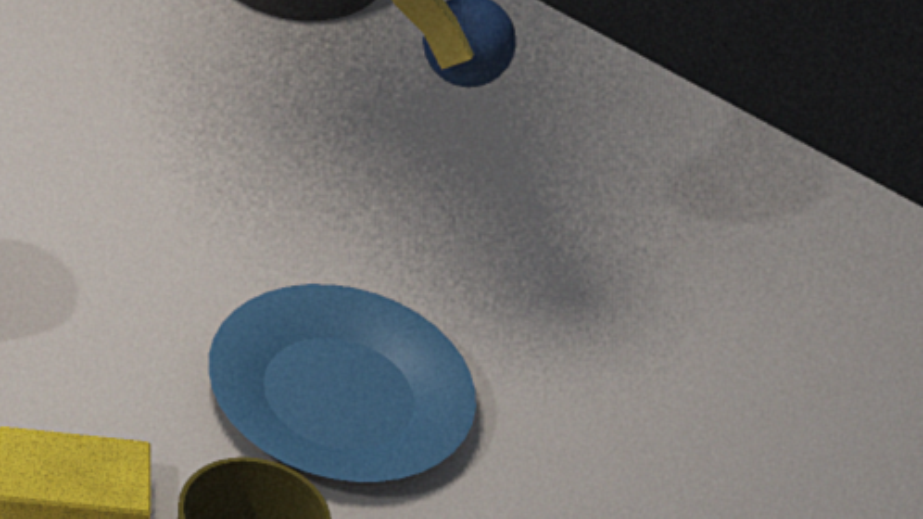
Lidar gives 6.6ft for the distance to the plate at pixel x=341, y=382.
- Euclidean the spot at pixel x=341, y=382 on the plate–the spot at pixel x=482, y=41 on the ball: 0.6ft
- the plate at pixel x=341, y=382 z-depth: 6.6ft
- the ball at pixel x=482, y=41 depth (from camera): 6.5ft
